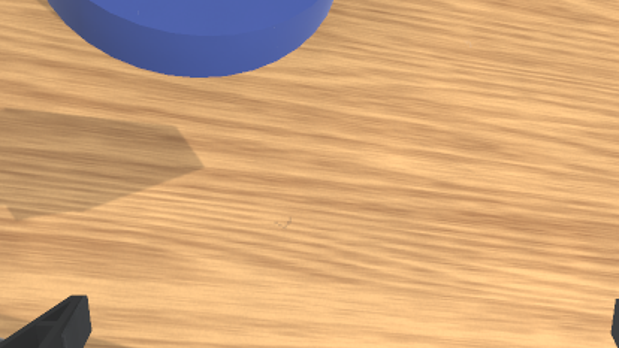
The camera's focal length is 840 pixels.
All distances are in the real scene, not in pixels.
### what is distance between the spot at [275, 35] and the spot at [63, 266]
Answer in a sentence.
From the spot at [275, 35] to the spot at [63, 266] it is 93 millimeters.

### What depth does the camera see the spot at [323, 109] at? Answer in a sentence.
The camera is separated from the spot at [323, 109] by 273 millimeters.

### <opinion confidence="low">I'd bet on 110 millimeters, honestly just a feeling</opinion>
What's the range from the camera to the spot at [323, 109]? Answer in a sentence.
Along the camera's viewing axis, the spot at [323, 109] is 273 millimeters out.

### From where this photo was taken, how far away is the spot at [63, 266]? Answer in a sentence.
Seen from the camera, the spot at [63, 266] lies at a depth of 236 millimeters.

